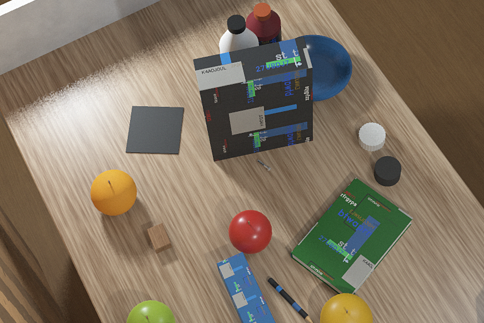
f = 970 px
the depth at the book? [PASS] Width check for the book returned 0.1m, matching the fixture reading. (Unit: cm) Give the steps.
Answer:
Real size = 10.0 cm (from the question)
Endpoints: (323, 214), (380, 261)
Apparent size = √((380 − 323)² + (261 − 214)²) = 74 px
Depth = focal length × real size / apparent size = 970 × 10.0 / 74 = 131.1 cm
